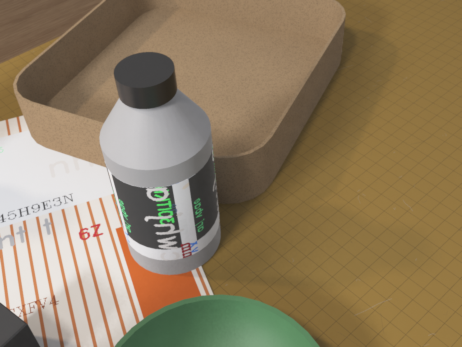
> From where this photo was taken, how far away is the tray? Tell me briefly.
About 50.9 cm from the camera.
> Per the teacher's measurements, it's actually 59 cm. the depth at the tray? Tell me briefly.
59 cm, as you mentioned.
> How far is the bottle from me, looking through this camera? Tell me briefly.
Depth: 34.7 cm.
